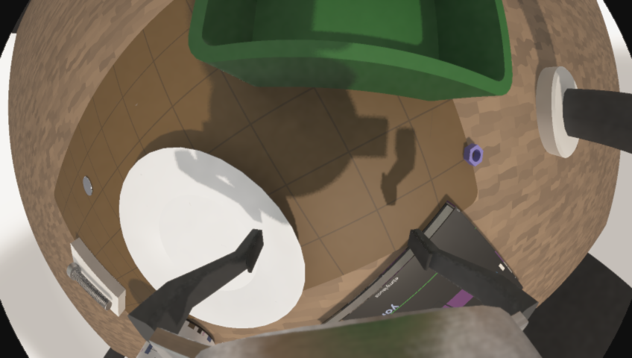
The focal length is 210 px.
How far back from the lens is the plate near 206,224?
12.7 centimetres
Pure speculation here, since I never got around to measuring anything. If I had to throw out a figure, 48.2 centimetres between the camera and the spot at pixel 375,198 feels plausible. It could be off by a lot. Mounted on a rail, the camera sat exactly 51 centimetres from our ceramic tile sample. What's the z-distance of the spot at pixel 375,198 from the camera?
12.6 centimetres
